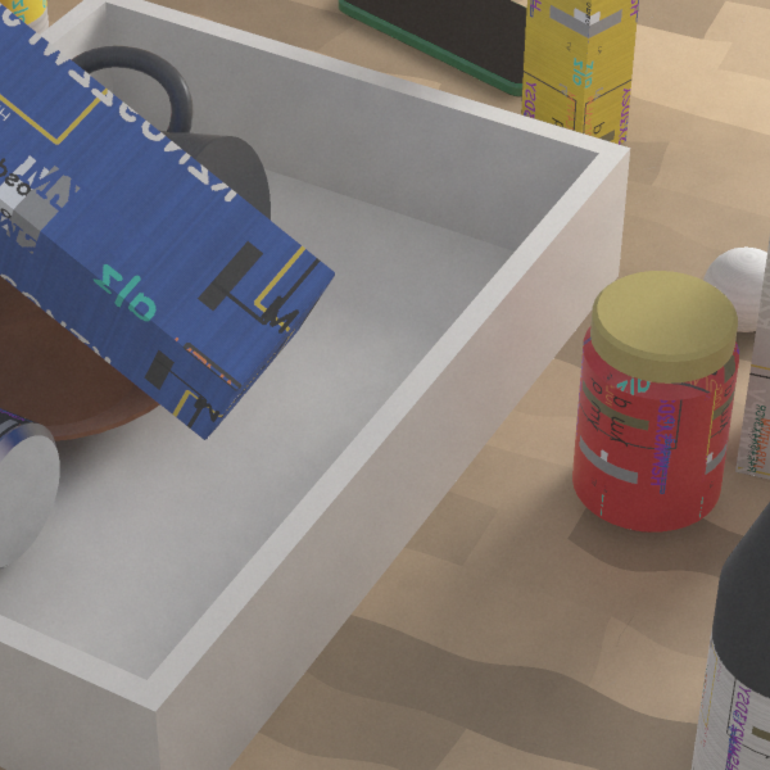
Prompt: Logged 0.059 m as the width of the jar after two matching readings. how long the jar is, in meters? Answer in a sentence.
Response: It's 0.104 m long.

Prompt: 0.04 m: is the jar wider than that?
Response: Yes.

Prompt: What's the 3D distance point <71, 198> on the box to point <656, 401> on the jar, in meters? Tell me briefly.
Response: 0.232 m

